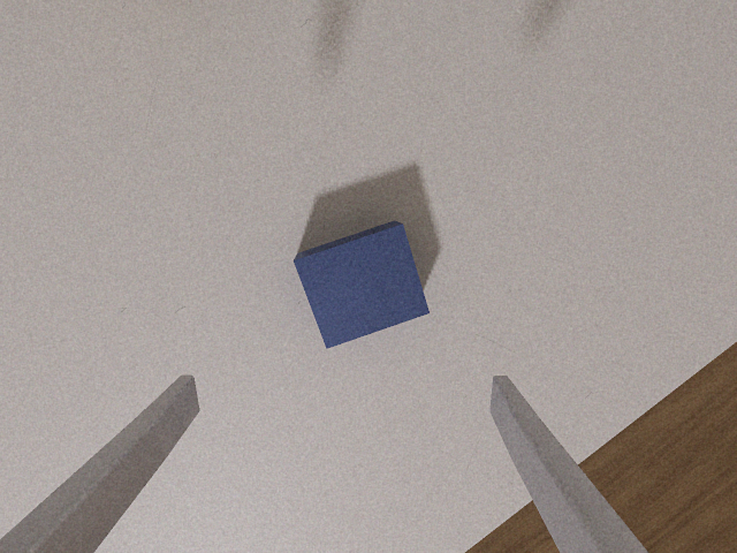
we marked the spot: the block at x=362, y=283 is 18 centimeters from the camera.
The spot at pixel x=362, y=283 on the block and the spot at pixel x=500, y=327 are 9 centimeters apart.
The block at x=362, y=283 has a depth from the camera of 18 centimeters.
